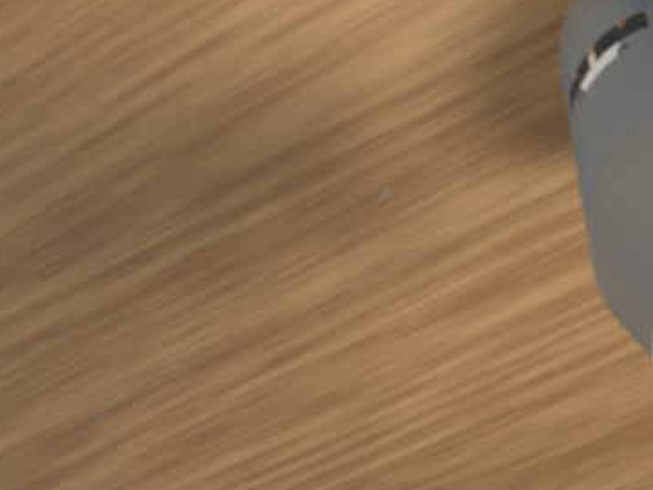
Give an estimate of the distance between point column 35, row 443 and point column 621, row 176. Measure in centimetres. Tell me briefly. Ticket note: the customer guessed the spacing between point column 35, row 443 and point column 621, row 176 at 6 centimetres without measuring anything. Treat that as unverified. Straight line: 21.4 centimeters.
